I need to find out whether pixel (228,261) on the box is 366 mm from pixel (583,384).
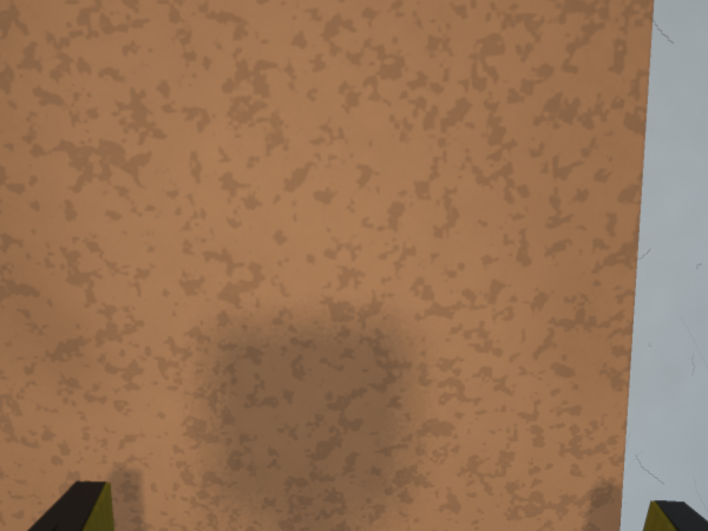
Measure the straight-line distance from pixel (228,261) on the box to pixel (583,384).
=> around 71 mm
